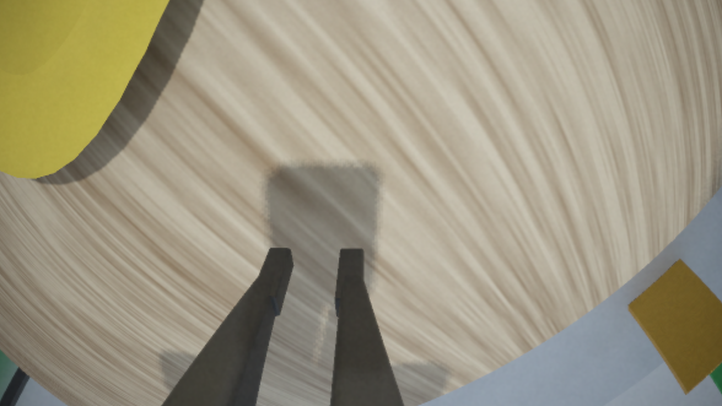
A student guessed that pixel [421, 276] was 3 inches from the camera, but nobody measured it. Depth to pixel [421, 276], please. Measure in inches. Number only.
5
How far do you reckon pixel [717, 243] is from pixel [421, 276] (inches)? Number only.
110
